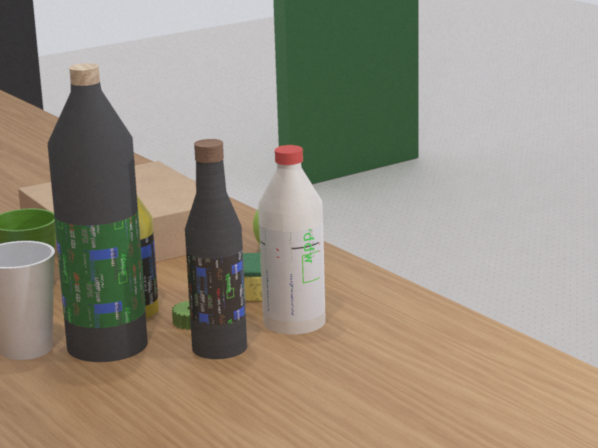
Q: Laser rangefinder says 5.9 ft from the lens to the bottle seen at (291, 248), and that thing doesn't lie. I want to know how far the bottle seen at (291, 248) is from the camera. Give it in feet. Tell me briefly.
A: That's 5.9 ft.
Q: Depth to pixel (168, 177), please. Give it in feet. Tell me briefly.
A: 7.3 ft from the camera.
